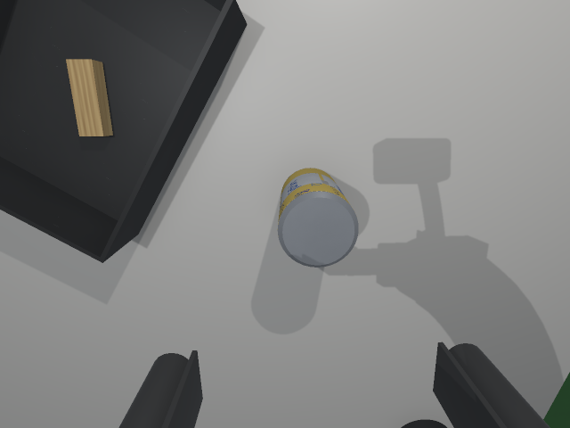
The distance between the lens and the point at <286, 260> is 40.1 centimetres.
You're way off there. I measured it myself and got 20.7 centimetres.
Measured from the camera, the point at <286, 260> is 20.7 centimetres away.
